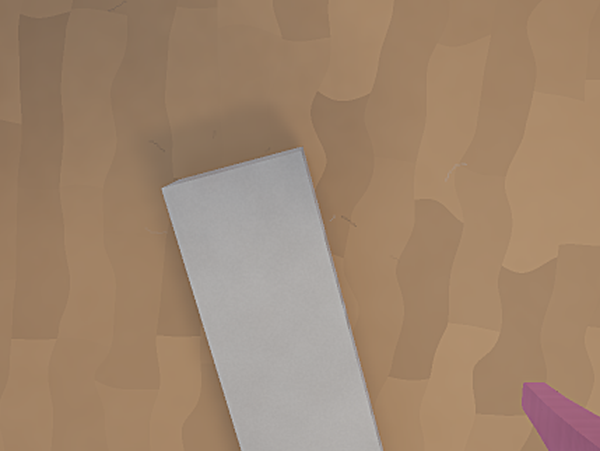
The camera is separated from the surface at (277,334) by 0.184 metres.
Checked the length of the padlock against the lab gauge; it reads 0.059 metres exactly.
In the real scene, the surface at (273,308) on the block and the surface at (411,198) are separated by 0.058 metres, point to point.
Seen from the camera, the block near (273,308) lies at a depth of 0.182 metres.
